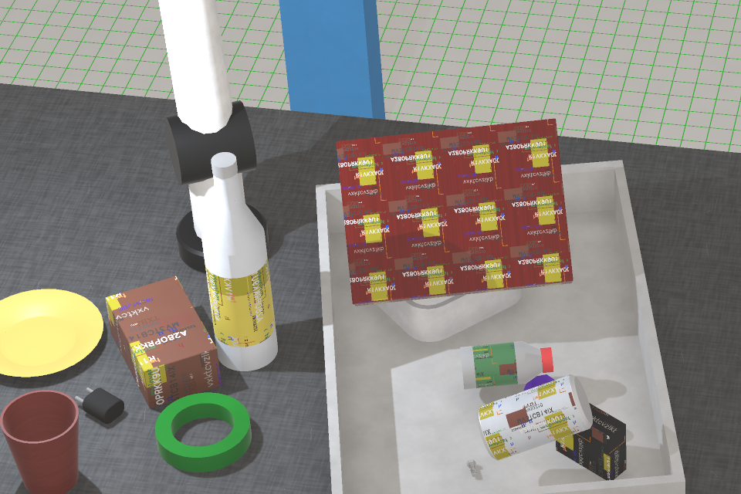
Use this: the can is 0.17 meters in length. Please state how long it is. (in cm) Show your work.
Actual size = 17.0 cm (given)
No estimate is needed, so the answer is 17.0 cm.
